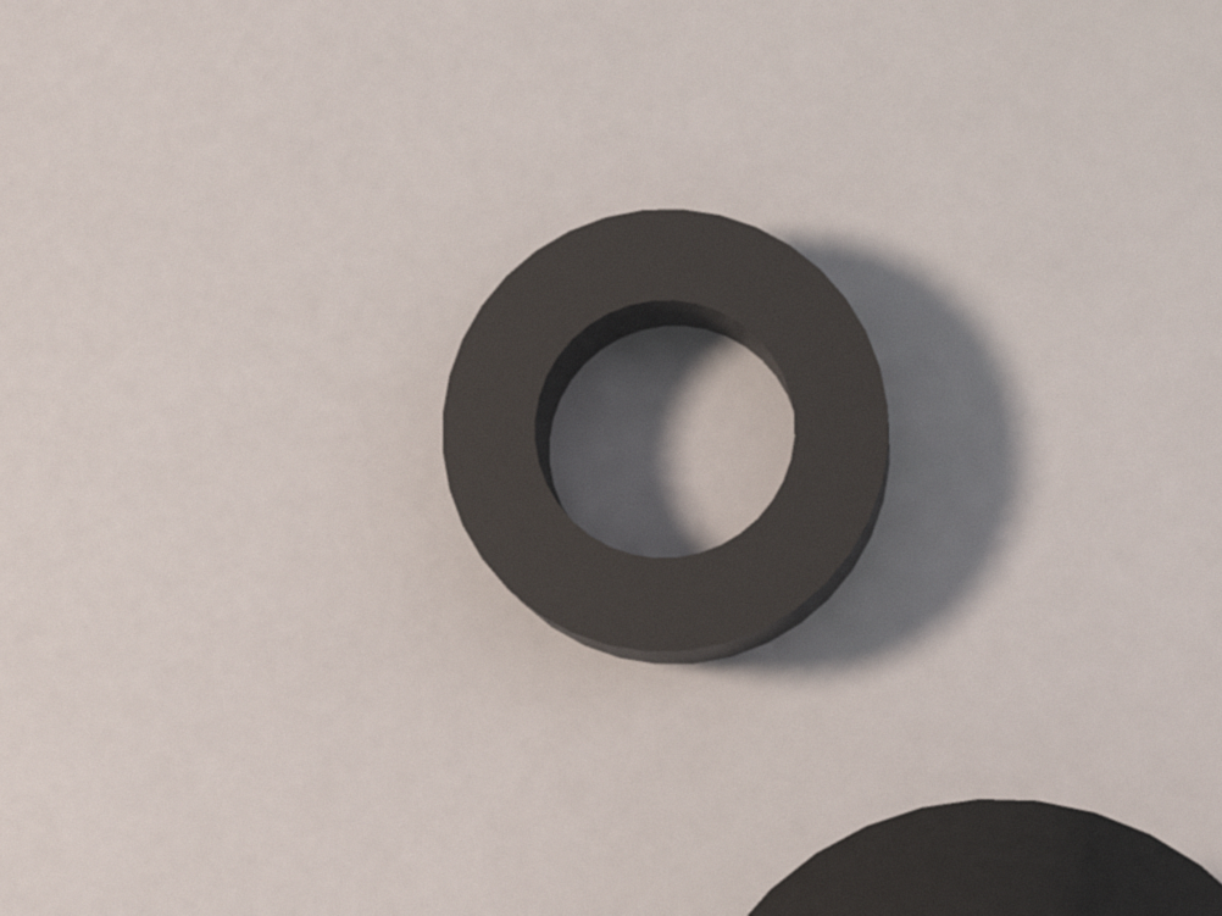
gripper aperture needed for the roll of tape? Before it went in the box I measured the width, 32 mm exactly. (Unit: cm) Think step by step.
Physical size = 3.2 cm (given)
So the width is 3.2 cm.
